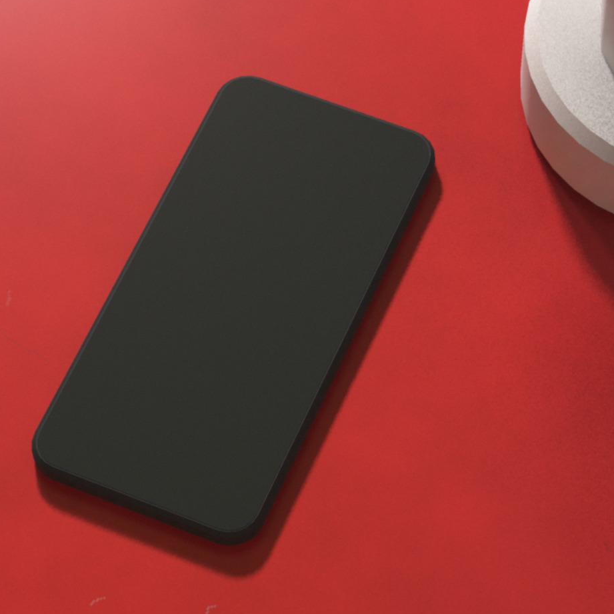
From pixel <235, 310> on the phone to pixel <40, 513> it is 3.6 inches.
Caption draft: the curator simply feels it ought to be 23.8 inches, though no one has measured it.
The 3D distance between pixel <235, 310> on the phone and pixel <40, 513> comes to 3.6 inches.
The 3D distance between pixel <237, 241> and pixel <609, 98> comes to 5.1 inches.
